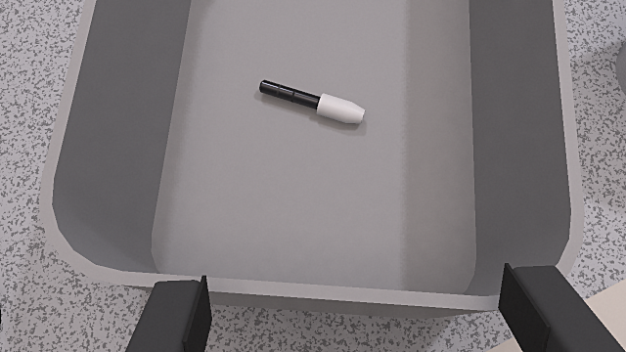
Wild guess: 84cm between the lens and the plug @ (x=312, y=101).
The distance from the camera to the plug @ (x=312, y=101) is 23.2cm.
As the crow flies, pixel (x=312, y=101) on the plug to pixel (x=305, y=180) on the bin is 3.7cm.
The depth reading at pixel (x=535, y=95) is 16.4cm.
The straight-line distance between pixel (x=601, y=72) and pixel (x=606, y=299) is 11.1cm.
